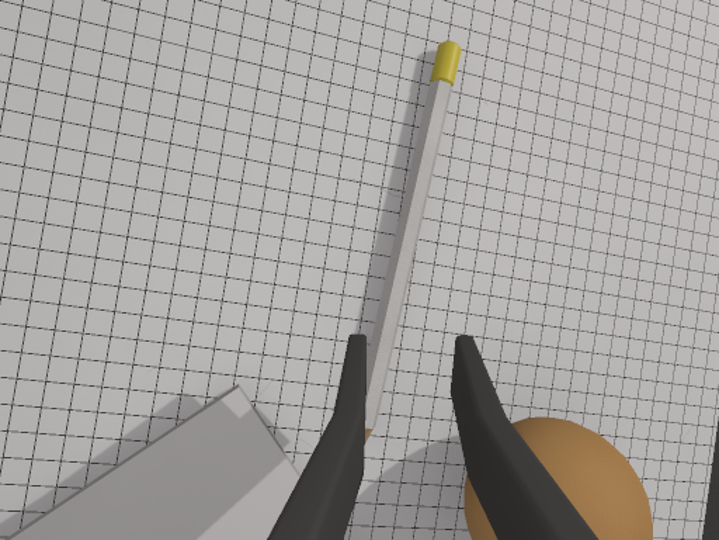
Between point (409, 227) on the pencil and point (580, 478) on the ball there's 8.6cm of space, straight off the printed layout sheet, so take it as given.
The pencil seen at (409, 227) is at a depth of 15.8cm.
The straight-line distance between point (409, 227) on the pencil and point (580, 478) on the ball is 8.6cm.
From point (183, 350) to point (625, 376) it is 16cm.
